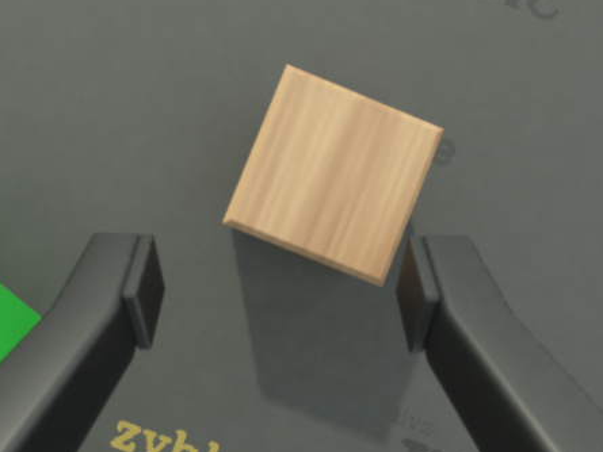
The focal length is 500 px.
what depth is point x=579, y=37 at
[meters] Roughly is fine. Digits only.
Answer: 0.16
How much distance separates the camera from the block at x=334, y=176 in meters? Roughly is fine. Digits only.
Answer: 0.11
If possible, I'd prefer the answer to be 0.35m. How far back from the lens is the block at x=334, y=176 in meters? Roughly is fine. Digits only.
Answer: 0.11
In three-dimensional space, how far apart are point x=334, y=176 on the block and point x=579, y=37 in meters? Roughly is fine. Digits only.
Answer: 0.1
